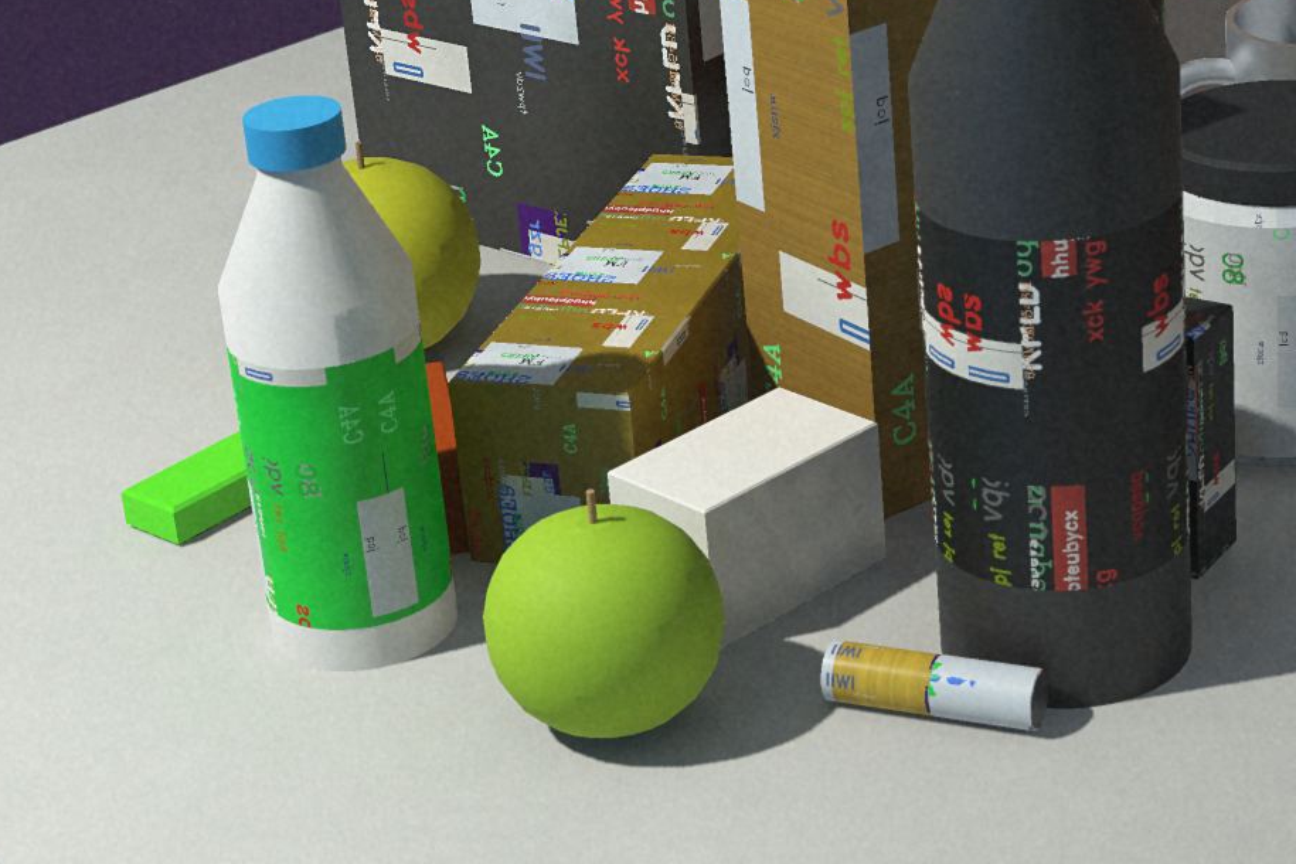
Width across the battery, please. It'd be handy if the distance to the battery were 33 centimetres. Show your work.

Depth ≈ 91.0 cm
Edge pixels: (930, 714), (938, 655)
Span in pixels = √((938 − 930)² + (714 − 655)²) = 60 px
Focal length ≈ 3100 px
Actual span = depth × span in pixels ÷ focal length = 91.0 × 60 ÷ 3100 = 1.8 cm
